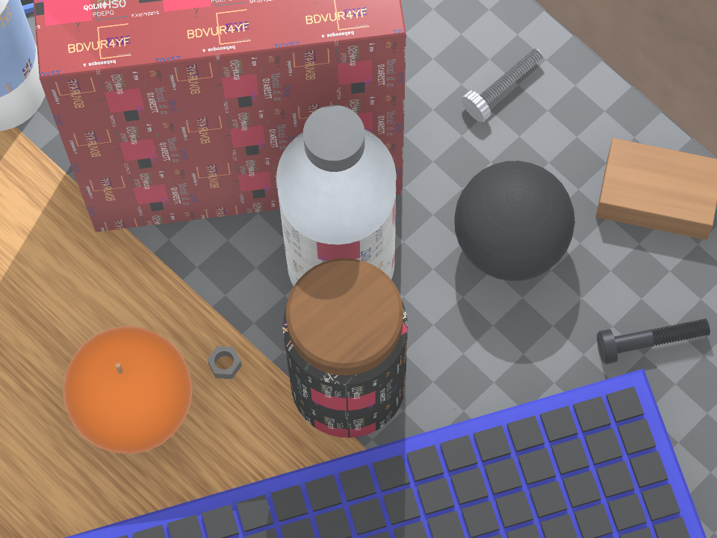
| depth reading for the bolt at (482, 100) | 109.6 centimetres |
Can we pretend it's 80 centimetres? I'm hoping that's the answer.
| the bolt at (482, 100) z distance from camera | 109.6 centimetres |
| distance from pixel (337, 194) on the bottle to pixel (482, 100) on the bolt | 18.4 centimetres |
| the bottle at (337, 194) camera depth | 94.3 centimetres |
